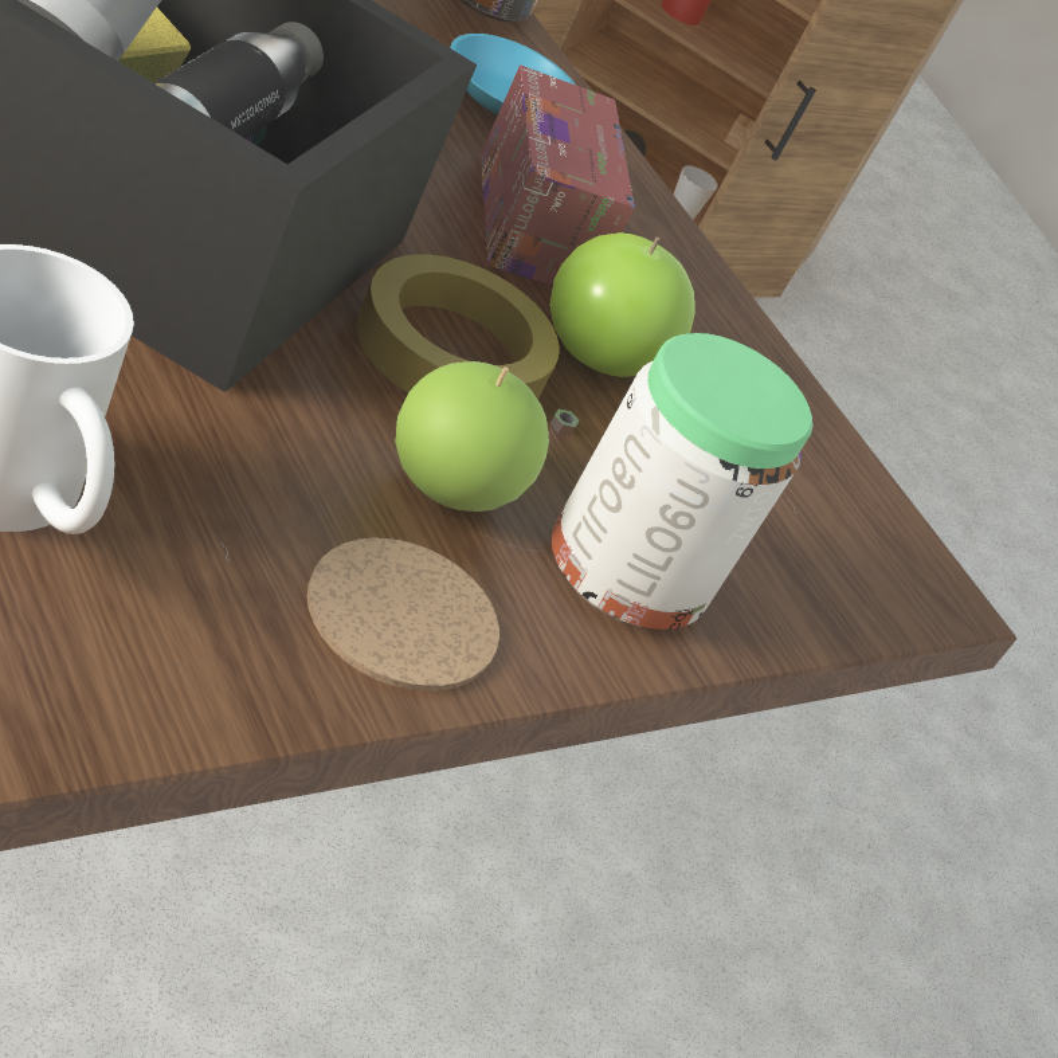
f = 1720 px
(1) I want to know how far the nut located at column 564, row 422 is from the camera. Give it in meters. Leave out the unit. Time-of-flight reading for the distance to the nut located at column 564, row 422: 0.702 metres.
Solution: 0.702
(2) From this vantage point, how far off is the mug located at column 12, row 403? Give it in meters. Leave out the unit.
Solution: 0.502
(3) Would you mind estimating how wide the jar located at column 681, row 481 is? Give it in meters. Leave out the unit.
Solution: 0.064
